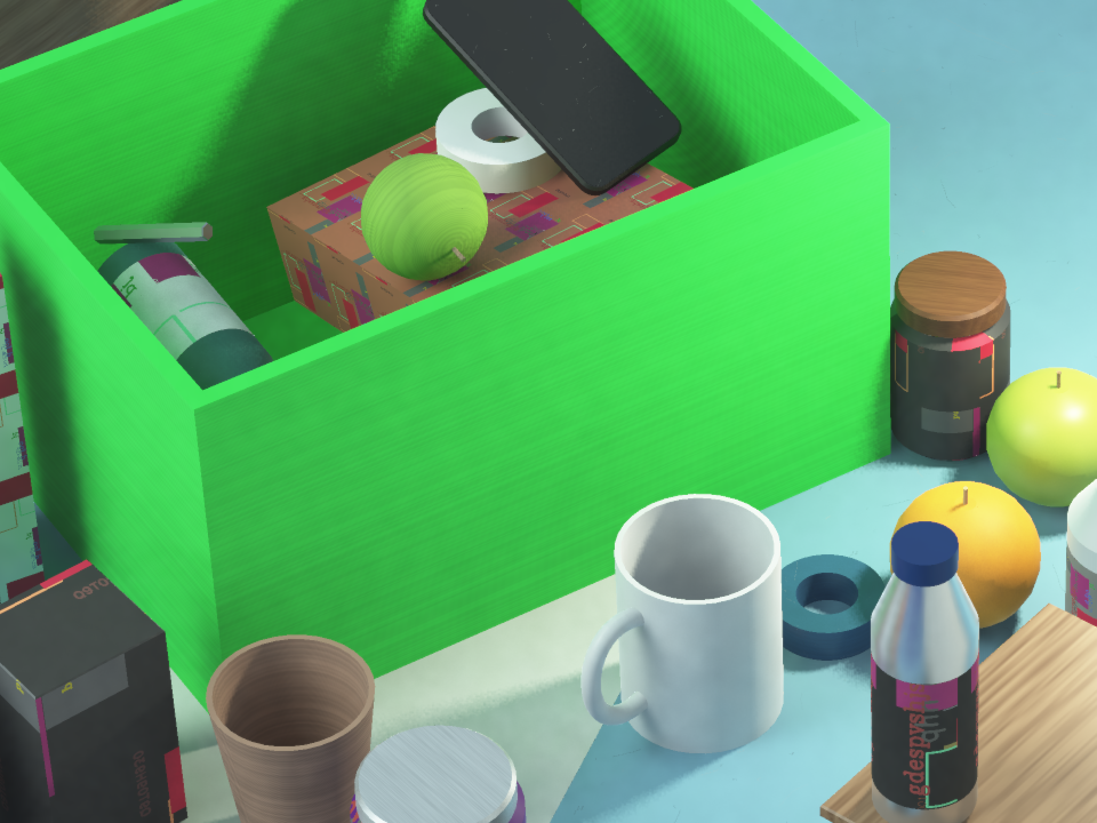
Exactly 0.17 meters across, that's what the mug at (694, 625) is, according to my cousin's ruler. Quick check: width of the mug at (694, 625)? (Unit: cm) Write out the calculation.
Physical size = 17.0 cm (as stated)
There's nothing to calculate: the width is 17.0 cm.
